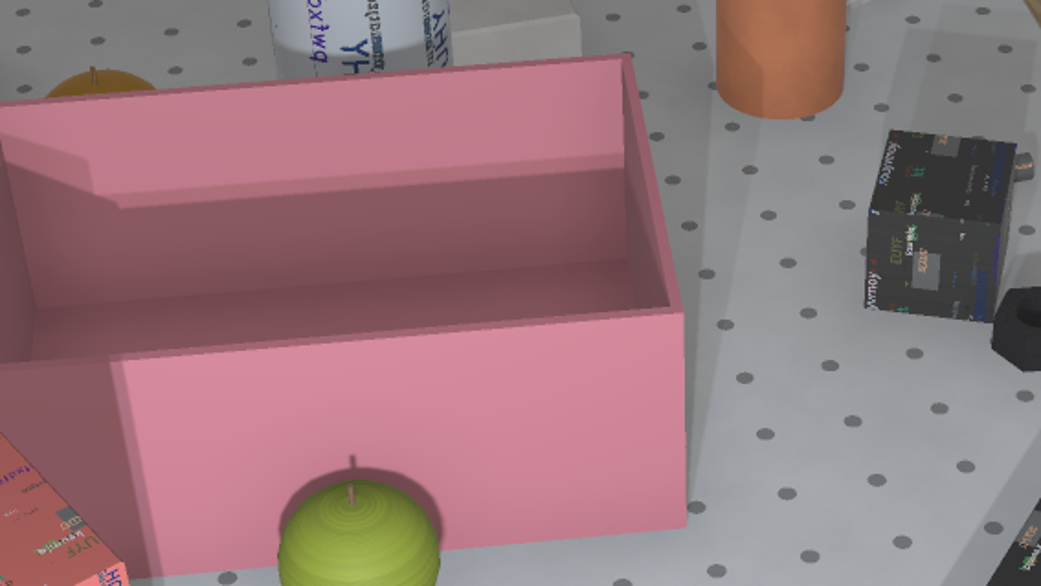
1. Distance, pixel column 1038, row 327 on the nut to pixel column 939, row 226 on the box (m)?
0.066
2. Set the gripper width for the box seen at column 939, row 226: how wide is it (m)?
0.065
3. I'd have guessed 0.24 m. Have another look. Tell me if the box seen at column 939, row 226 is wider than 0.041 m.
Yes
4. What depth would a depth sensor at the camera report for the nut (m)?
1.181
